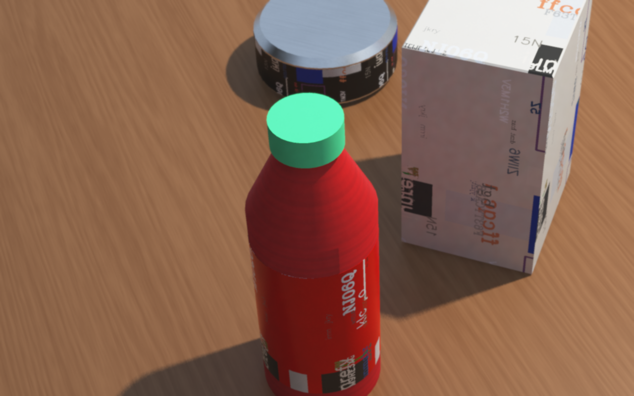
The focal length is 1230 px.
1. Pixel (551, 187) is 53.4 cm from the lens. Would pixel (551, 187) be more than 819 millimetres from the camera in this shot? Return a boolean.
false
